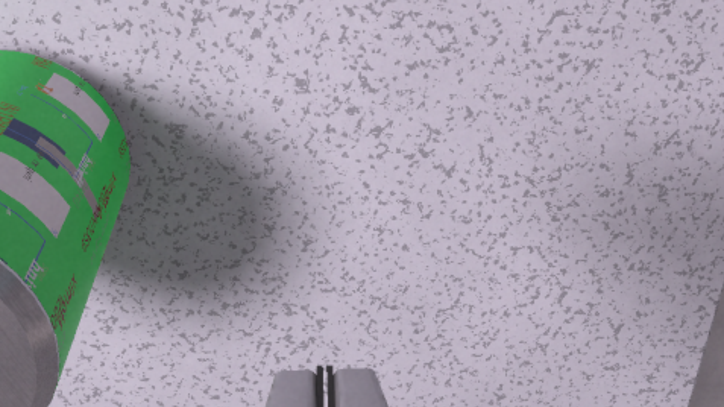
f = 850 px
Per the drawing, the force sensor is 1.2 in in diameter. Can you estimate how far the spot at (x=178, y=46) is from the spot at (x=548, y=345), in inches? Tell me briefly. 7.3 in
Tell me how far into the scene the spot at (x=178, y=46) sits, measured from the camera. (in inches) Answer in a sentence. The spot at (x=178, y=46) sits about 10.6 in away.
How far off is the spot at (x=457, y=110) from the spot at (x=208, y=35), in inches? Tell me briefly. approx 3.4 in
